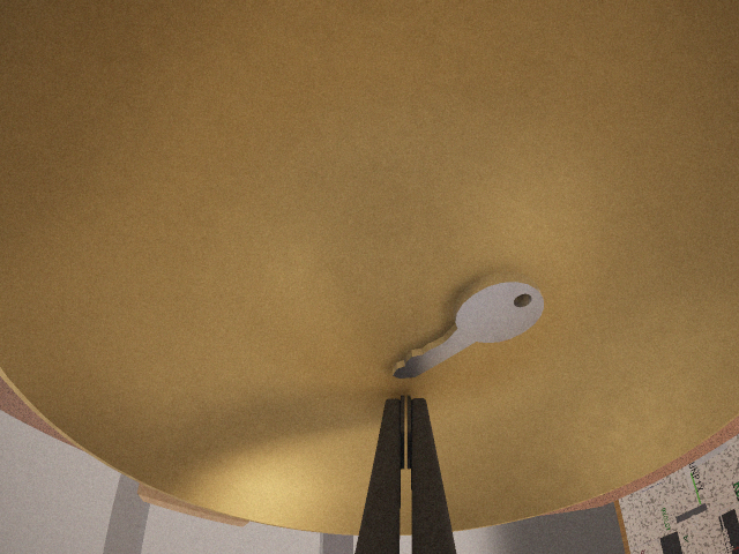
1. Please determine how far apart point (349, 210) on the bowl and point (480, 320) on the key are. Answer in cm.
A string stretched from point (349, 210) on the bowl to point (480, 320) on the key would measure 3.6cm.
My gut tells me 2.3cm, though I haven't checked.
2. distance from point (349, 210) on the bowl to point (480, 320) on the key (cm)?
The straight-line distance between point (349, 210) on the bowl and point (480, 320) on the key is 3.6cm.
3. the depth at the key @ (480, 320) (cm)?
The depth of the key @ (480, 320) is 7.6cm.
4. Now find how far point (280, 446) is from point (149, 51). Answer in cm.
Measured point to point, point (149, 51) and point (280, 446) are 10.3cm apart.
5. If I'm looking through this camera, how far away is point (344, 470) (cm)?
The z-distance from the camera to point (344, 470) is 10.8cm.
